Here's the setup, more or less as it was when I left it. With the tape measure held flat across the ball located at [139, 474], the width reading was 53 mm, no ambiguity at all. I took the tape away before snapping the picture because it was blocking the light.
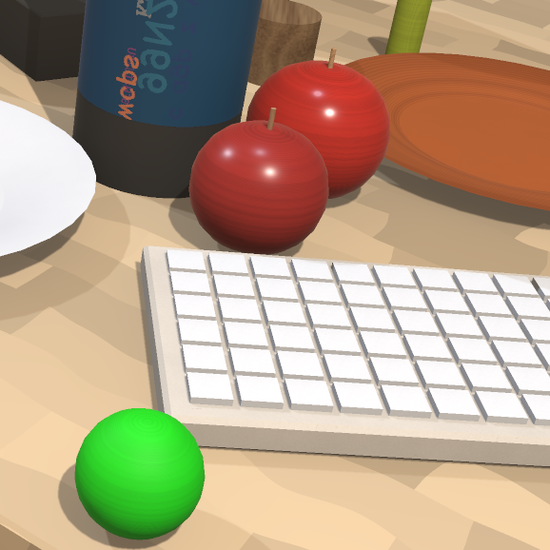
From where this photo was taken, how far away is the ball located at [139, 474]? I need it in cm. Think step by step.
Real span = 5.3 cm (from the question)
Edges: (75, 473), (204, 473)
Apparent span = 204 − 75 = 129 px
Focal length ≈ 1220 px
Distance = focal length × real span / apparent span = 1220 × 5.3 / 129 = 50.1 cm
